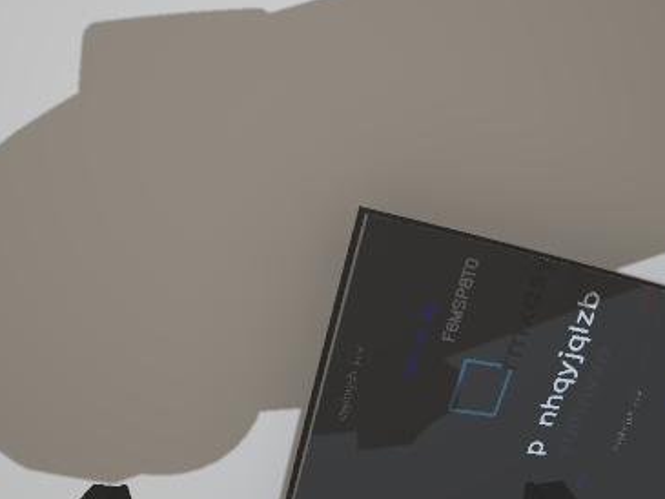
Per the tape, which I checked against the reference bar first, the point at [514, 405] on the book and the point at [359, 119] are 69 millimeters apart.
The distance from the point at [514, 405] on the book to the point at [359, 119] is 69 millimeters.
